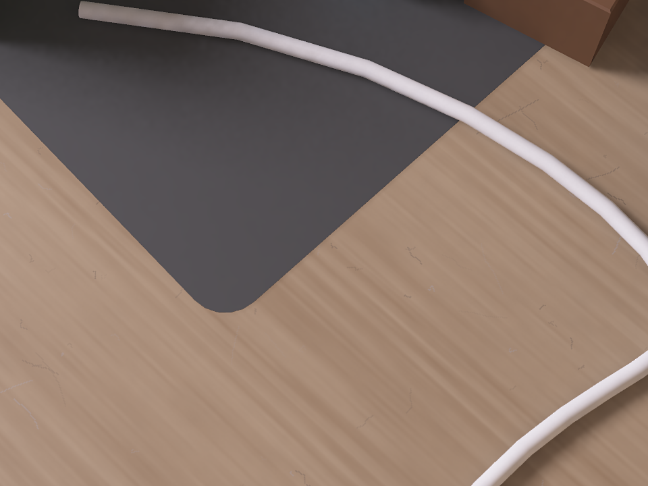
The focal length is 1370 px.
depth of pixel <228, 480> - 0.418 meters.
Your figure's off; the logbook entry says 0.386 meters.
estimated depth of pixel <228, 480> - 0.386 meters.
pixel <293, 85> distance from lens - 0.432 meters.
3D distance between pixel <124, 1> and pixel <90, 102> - 0.038 meters.
